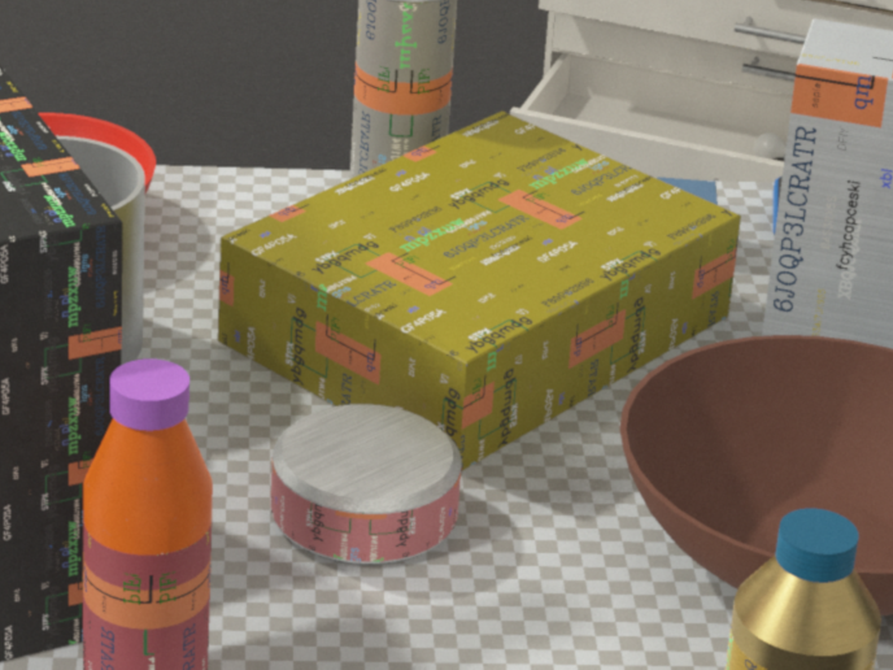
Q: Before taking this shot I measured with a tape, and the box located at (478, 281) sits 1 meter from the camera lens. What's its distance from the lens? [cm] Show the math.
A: Distance = 100.0 cm (given)
No estimate is needed, so the answer is 100.0 cm.
